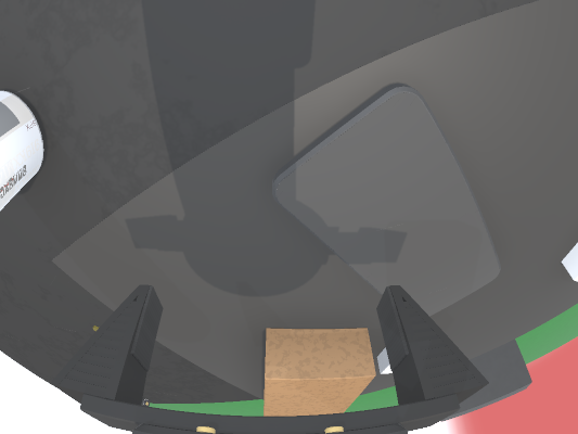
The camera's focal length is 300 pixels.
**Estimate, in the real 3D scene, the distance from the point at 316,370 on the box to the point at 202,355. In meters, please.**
It's about 0.115 m.

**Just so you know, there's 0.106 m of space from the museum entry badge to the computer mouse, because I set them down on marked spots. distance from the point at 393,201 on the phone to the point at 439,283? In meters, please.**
Around 0.081 m.

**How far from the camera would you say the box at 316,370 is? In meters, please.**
Looks like 0.189 m.

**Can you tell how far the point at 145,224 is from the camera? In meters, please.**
It's 0.151 m away.

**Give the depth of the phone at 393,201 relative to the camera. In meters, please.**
Estimated at 0.135 m.

